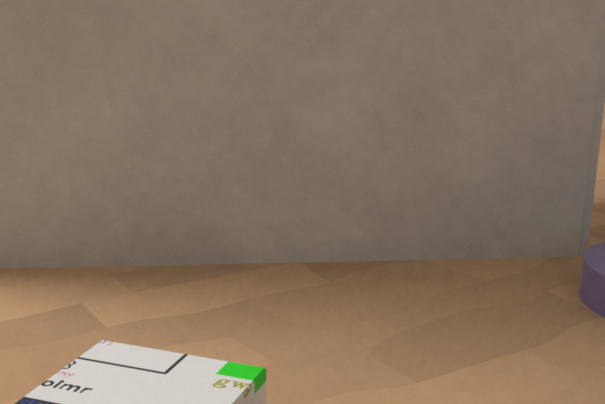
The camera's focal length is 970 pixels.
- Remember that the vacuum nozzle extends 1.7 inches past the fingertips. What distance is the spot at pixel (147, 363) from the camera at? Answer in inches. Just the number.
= 16
